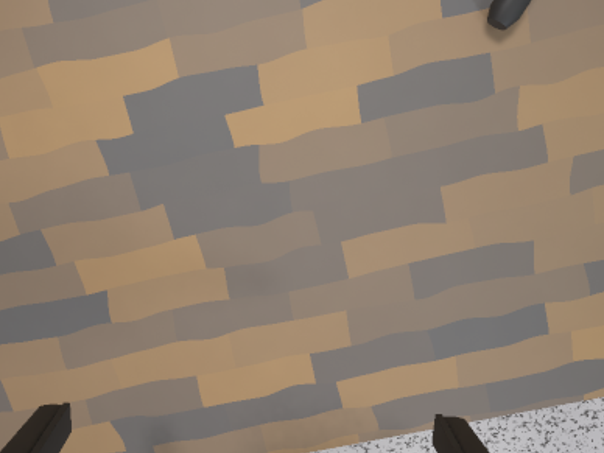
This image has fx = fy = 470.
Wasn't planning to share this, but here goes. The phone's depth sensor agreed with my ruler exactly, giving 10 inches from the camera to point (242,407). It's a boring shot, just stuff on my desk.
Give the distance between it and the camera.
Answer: 10 inches
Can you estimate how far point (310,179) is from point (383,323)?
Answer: 3.3 inches
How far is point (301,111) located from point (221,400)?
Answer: 6.2 inches
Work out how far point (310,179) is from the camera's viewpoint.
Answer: 8.8 inches
